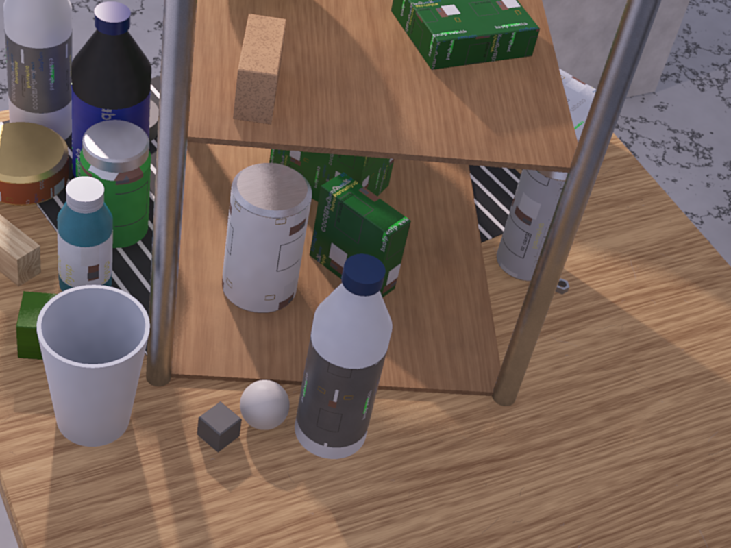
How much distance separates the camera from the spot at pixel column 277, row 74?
89 cm
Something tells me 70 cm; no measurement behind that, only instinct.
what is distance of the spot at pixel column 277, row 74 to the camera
89 cm
